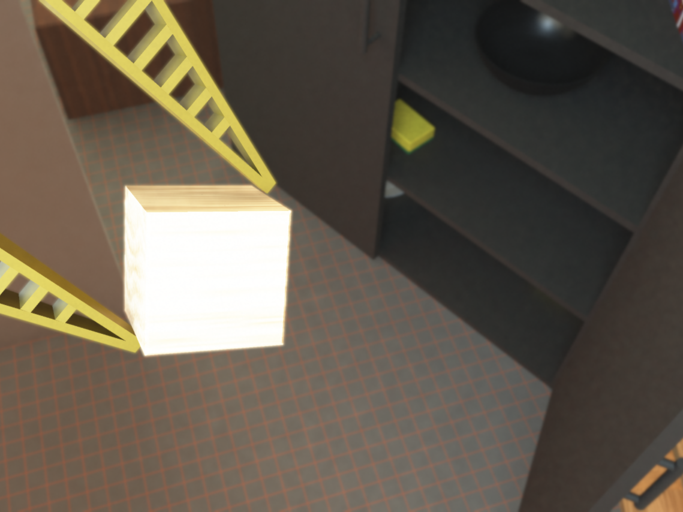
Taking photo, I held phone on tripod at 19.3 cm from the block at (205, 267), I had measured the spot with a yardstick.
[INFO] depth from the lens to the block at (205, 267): 19.3 cm.
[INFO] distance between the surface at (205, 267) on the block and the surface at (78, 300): 3.3 cm.
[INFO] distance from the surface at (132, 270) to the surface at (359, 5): 91.2 cm.
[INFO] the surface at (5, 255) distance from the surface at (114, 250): 133.1 cm.
